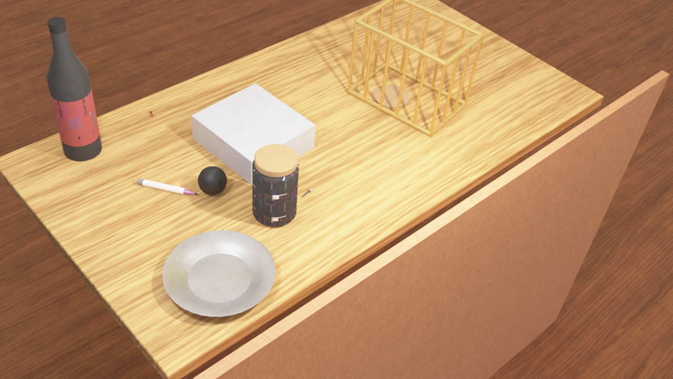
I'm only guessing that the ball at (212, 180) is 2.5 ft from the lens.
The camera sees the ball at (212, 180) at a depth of 4.7 ft.
